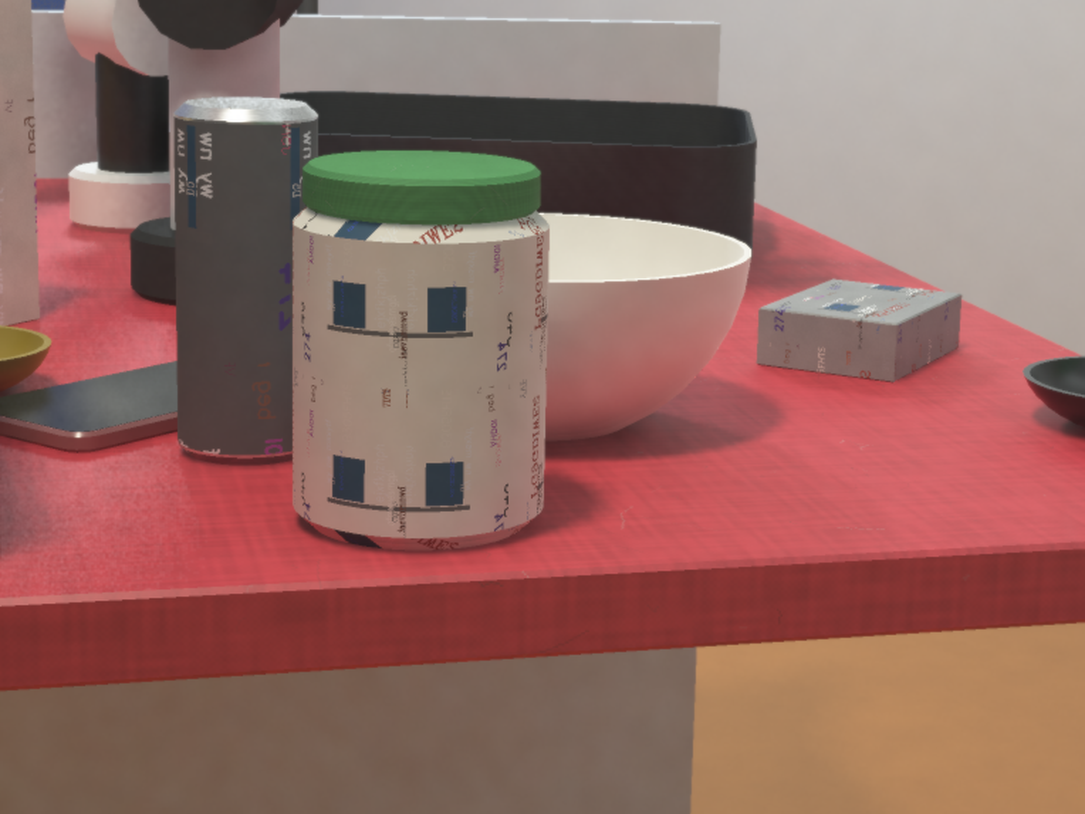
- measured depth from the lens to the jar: 73.6 centimeters.
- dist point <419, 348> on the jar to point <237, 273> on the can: 13 centimeters.
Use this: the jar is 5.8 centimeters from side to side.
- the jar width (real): 5.8 centimeters.
